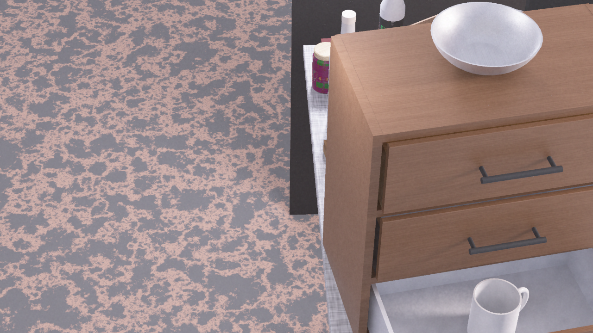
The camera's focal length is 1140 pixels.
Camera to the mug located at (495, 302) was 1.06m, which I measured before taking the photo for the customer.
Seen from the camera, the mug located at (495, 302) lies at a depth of 1.06m.
